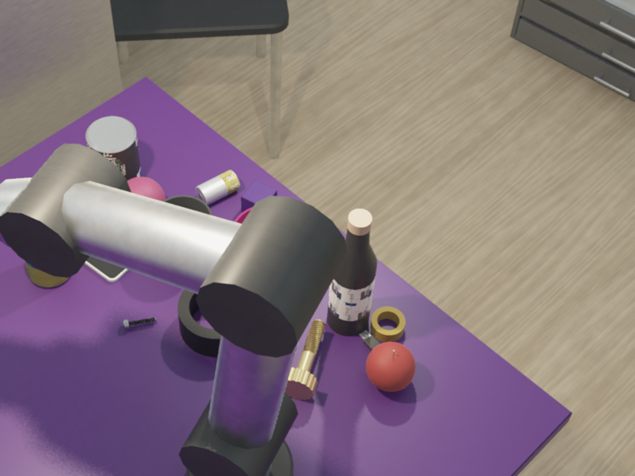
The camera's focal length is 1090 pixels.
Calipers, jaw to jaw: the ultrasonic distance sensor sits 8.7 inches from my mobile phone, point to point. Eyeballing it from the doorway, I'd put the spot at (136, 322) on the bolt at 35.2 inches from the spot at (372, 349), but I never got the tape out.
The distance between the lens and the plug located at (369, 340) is 60.1 inches.
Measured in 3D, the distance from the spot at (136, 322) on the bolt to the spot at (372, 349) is 13.1 inches.
